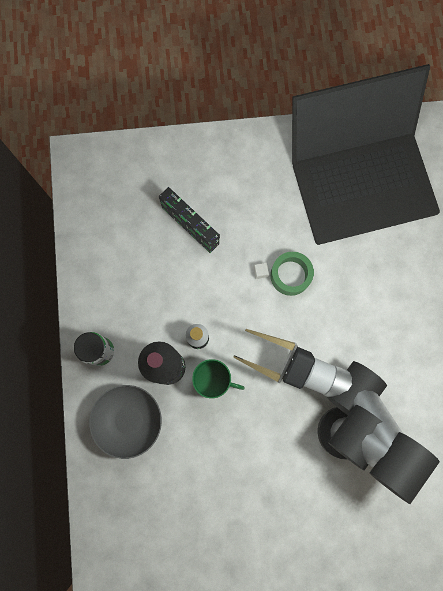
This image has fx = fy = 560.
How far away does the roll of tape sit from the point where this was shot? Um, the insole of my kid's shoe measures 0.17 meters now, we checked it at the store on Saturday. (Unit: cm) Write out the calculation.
Real size ~ 11.1 cm
Edges: (276, 289), (307, 258)
Size in pixels = sqrt((307 - 276)**2 + (289 - 258)**2) = 44 px
Depth = focal length * real size / size in pixels = 560 * 11.1 / 44 = 141.3 cm
